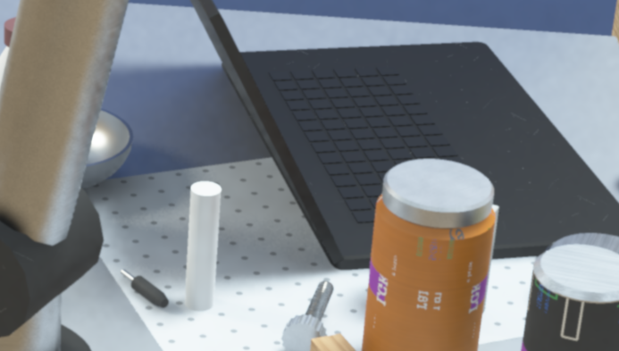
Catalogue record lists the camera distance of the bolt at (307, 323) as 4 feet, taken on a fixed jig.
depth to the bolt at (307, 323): 4 feet.
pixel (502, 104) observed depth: 5 feet.
